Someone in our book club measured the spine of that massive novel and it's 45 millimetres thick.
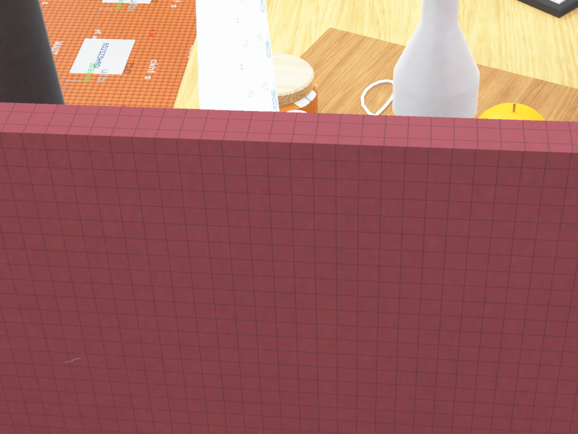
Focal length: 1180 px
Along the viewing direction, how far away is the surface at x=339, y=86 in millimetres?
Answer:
Maybe 1372 millimetres.
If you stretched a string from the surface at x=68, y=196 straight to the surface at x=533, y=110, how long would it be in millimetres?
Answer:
Roughly 811 millimetres in a straight line.
